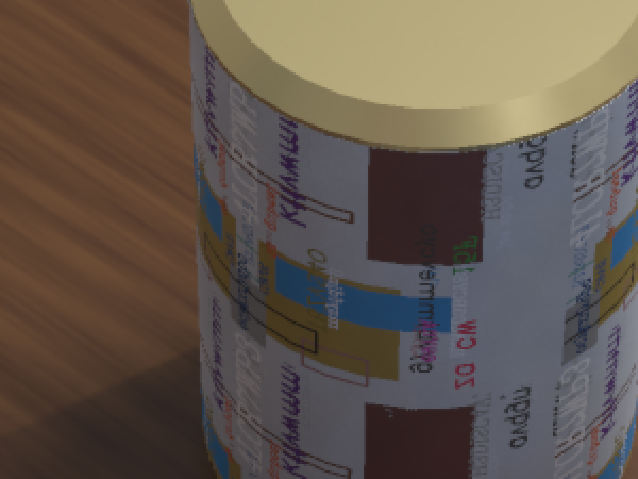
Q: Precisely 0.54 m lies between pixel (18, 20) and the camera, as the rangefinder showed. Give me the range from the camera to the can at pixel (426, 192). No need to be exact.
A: About 0.42 m.
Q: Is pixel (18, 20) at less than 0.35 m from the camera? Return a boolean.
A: False
